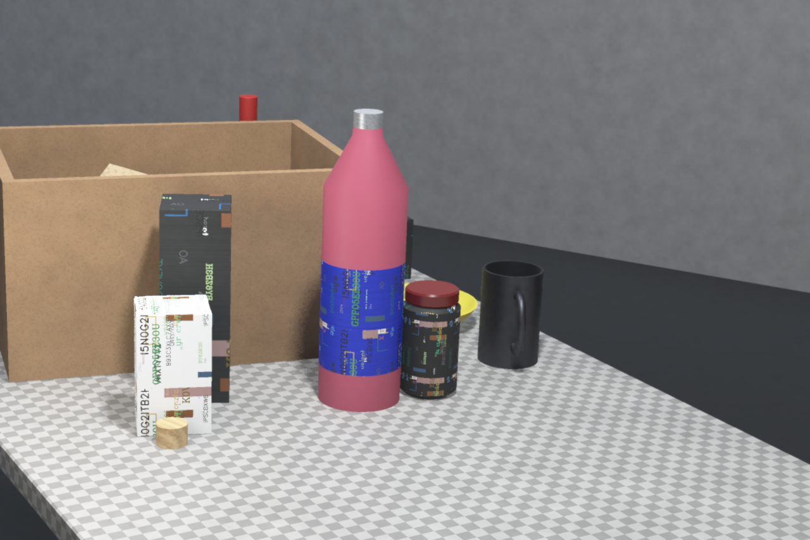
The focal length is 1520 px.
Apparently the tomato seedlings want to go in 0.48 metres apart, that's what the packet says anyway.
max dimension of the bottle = 0.32 metres.
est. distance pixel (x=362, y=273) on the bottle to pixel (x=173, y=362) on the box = 0.21 metres.
